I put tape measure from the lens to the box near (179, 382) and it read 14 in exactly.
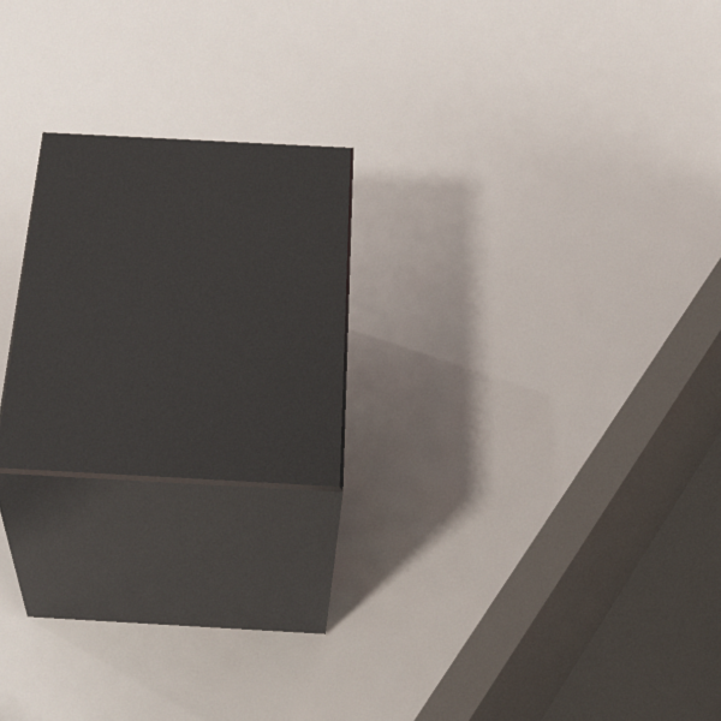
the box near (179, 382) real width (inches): 2.8
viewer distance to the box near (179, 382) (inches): 14
